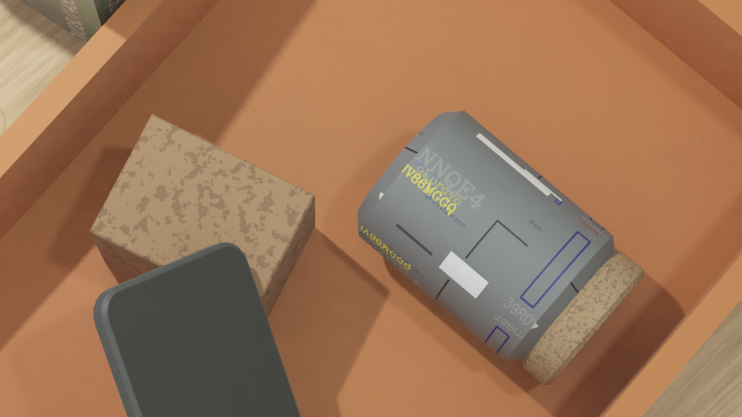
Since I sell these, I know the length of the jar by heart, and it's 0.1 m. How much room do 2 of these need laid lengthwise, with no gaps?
0.2 m
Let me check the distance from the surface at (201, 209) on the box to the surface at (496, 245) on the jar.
~0.112 m
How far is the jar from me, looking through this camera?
~0.845 m
